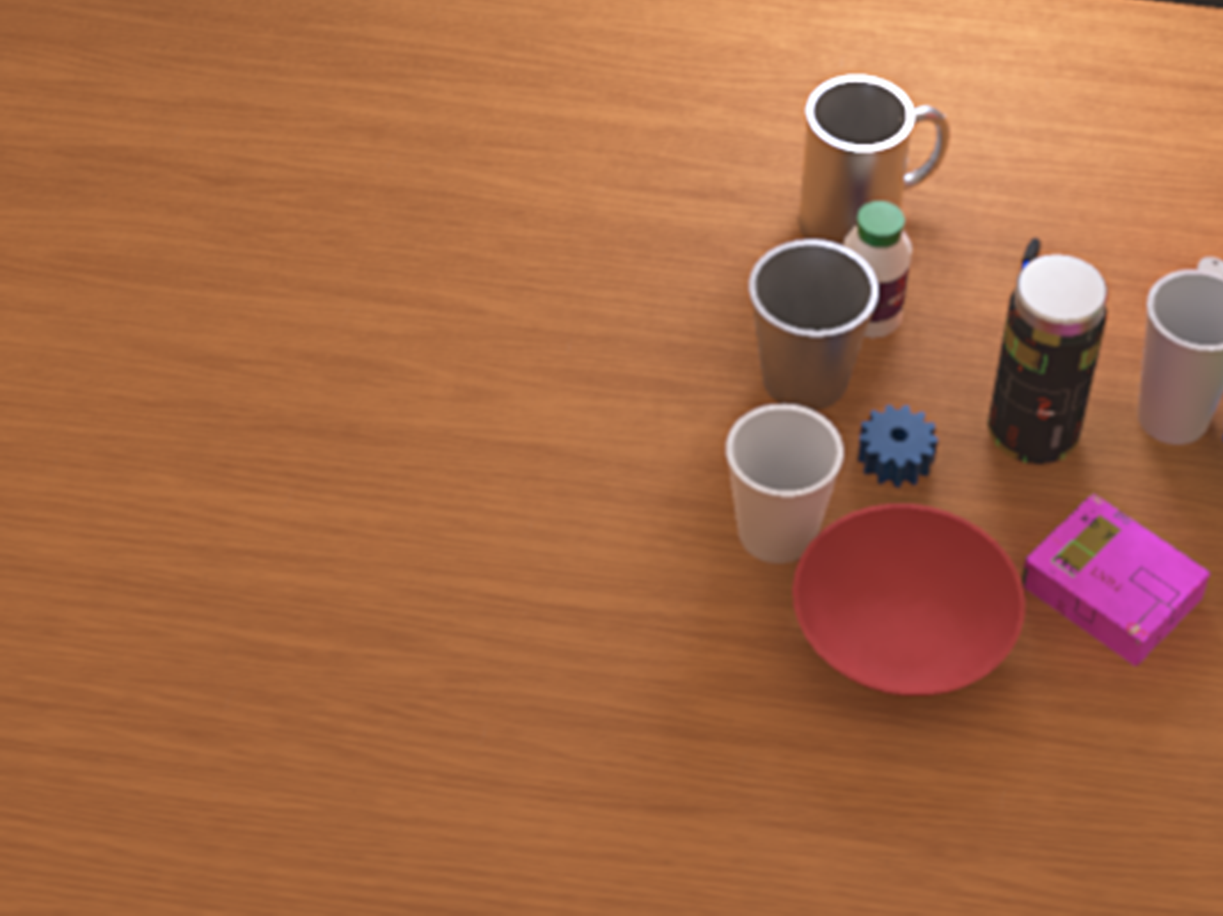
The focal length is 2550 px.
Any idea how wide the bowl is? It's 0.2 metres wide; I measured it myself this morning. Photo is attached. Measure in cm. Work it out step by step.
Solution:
Actual size ≈ 20.0 cm (your figure)
So the width is 20.0 cm.
